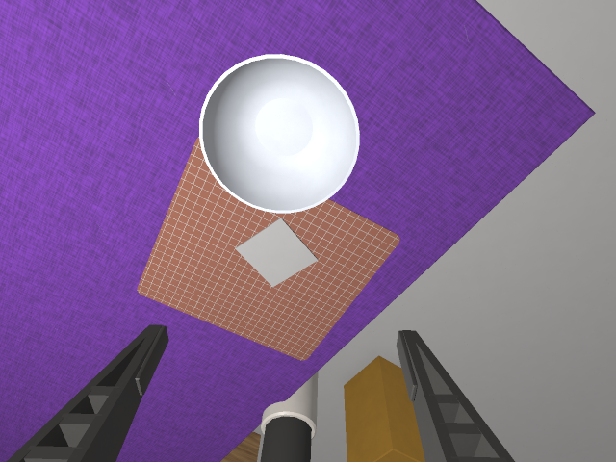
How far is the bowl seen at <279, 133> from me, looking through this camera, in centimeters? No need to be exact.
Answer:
approximately 40 centimetres
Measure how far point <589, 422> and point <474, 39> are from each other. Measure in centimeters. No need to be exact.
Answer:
approximately 245 centimetres
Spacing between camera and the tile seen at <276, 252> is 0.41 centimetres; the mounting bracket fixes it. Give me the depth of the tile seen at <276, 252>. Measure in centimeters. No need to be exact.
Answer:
Roughly 47 centimetres. The 0.41 centimetres figure must have the wrong number or unit.
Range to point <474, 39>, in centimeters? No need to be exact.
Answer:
approximately 35 centimetres
